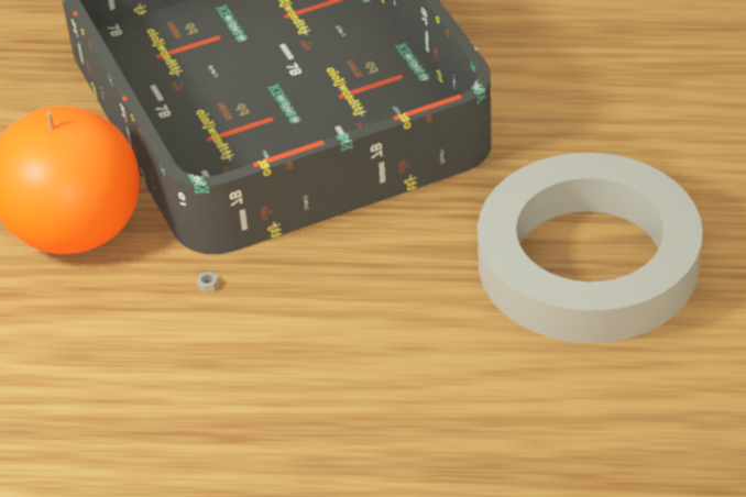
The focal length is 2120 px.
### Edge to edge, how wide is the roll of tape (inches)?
4.4 in.

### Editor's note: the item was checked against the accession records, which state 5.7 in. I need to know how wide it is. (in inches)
5.7 in.

